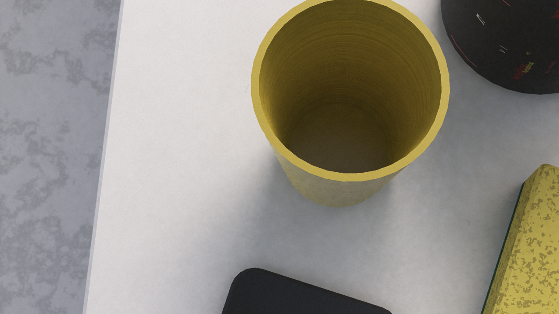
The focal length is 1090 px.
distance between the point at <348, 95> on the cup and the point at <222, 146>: 62 mm
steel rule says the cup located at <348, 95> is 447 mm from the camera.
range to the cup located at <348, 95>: 447 mm
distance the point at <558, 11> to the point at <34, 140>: 880 mm
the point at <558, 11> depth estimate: 368 mm
